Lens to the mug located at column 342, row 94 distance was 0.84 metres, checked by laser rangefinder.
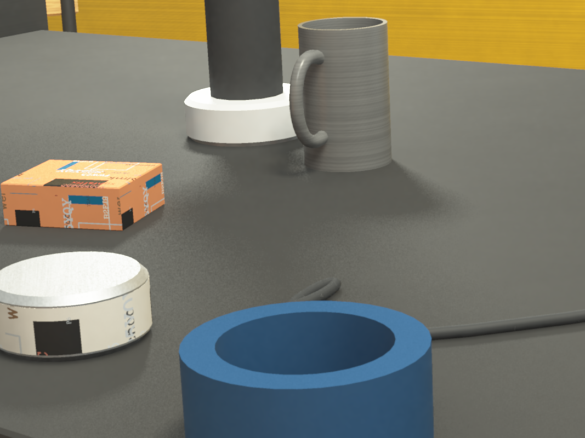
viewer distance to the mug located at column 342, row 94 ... 0.84 metres
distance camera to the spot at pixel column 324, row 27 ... 0.877 metres
